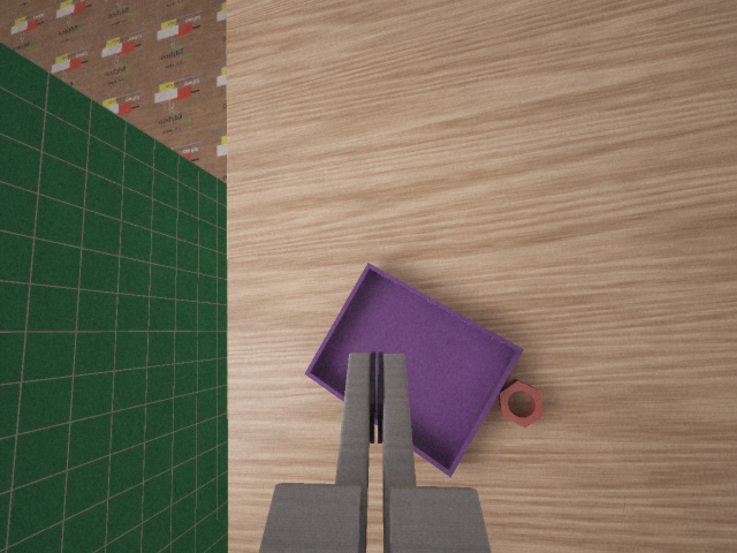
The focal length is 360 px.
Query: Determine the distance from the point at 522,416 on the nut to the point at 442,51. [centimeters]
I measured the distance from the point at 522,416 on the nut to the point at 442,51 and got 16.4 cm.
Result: 16.4 cm
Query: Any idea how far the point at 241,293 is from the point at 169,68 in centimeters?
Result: About 106.8 cm
